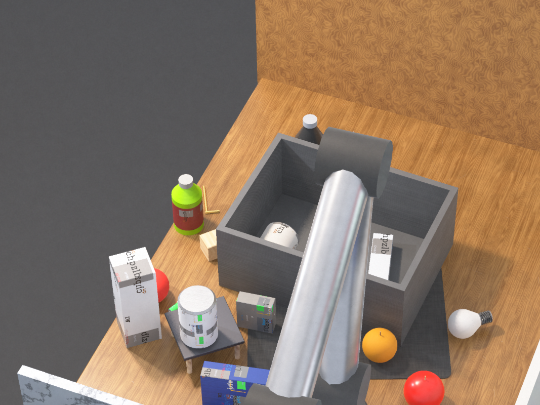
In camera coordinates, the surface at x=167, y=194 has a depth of 4.55 metres.
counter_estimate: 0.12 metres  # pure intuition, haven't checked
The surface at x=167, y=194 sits 4.55 metres from the camera.
